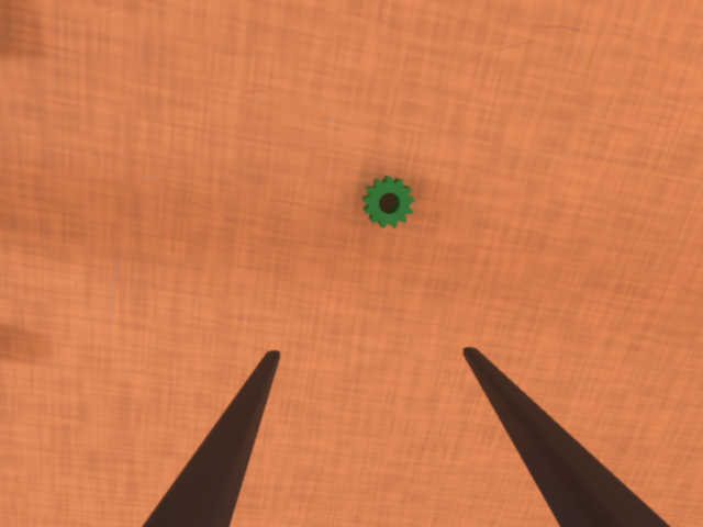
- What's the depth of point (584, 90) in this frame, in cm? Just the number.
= 24.1
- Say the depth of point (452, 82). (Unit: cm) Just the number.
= 23.6
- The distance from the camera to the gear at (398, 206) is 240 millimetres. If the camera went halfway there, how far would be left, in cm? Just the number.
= 12
